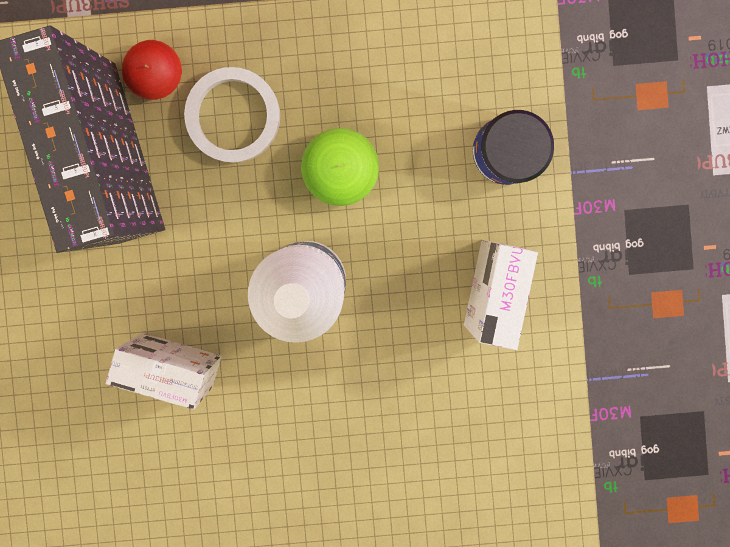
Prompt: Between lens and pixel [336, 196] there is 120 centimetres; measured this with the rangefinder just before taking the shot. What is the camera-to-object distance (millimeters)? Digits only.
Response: 1200

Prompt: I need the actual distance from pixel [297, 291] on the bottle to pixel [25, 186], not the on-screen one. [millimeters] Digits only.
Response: 398

